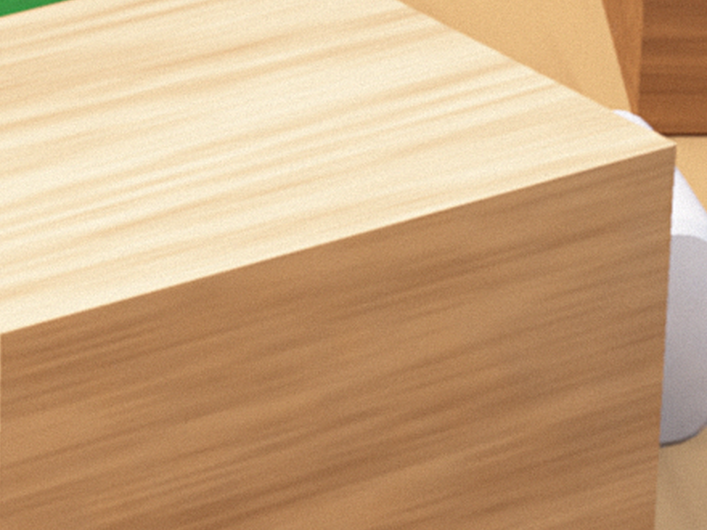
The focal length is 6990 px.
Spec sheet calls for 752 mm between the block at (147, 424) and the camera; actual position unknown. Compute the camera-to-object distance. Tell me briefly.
577 mm.
